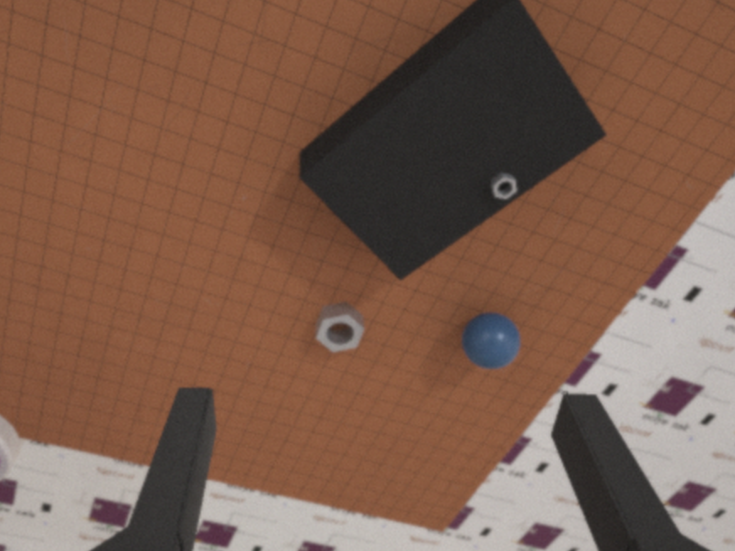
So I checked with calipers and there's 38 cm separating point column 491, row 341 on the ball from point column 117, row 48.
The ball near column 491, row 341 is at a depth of 55.7 cm.
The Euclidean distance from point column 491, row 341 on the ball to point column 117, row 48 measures 38 cm.
